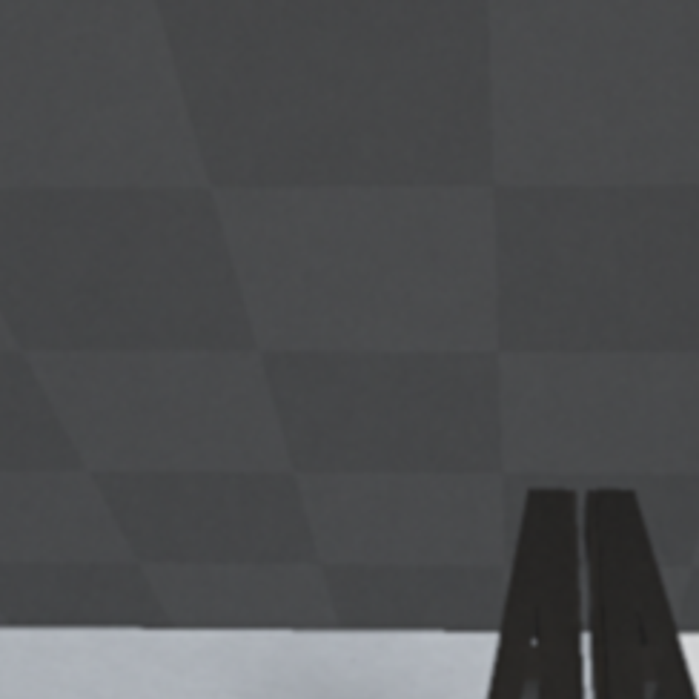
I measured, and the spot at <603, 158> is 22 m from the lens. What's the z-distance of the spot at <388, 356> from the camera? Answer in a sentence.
Its depth is about 27.6cm.

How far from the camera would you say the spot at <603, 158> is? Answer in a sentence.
I think there's been a mix-up: it looks like 21.6cm, not 22 m.

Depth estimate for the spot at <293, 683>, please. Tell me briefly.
Looks like 288.2cm.

